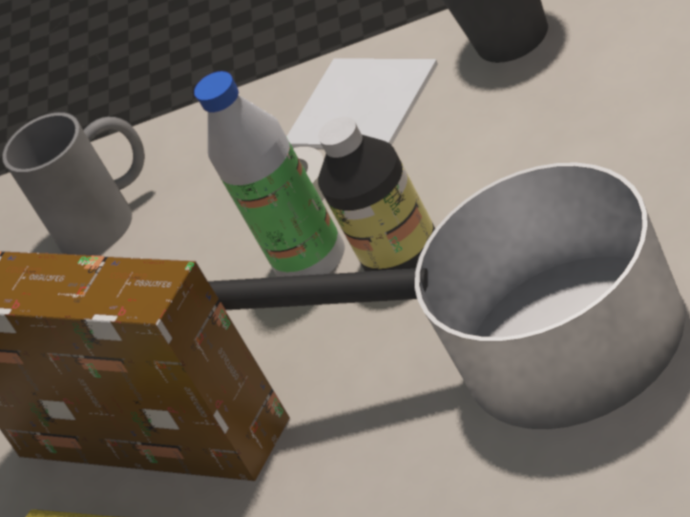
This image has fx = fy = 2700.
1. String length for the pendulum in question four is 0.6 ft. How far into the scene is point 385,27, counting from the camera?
11.3 ft.
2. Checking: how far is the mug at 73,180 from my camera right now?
7.1 ft.
